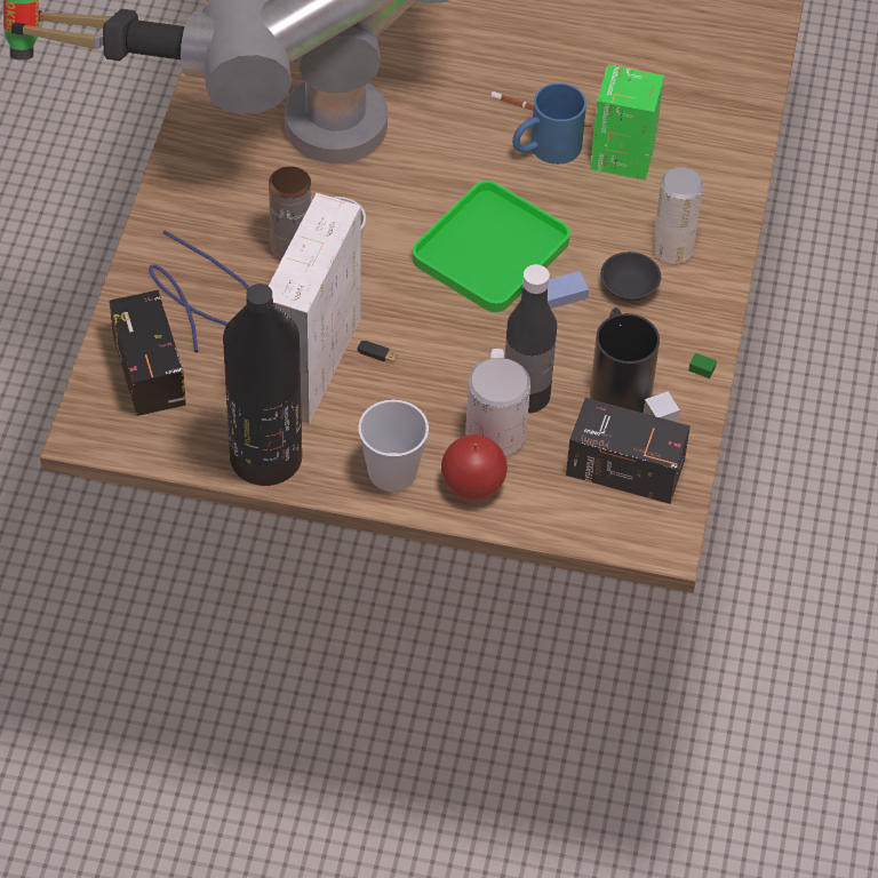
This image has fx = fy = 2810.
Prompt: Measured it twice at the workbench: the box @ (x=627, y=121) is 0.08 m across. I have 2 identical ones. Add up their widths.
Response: That would be 0.16 m.

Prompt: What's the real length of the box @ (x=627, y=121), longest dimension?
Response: The true length of the box @ (x=627, y=121), not its pixel size, is 0.15 m.

